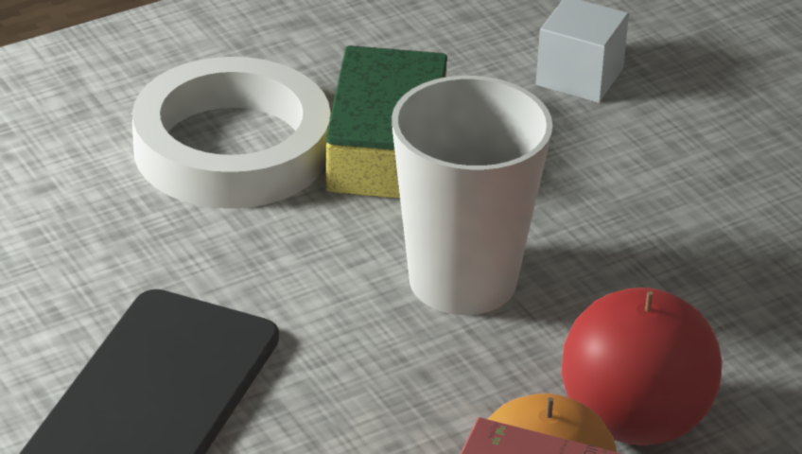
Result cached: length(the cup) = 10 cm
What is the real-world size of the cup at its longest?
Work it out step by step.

True span ≈ 10.0 cm, as given
Answer: 10.0 cm
